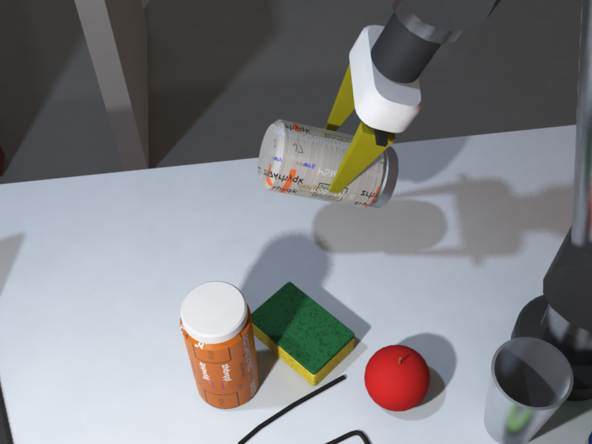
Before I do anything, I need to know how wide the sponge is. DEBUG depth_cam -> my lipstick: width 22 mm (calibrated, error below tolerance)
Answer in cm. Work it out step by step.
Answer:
Distance from the camera ≈ 84.1 cm
Edges: (280, 357), (322, 308)
Size in the image = √((322 − 280)² + (357 − 308)²) = 65 px
Focal length ≈ 780 px
Physical size = distance from the camera × size in the image / focal length = 84.1 × 65 / 780 = 7.0 cm
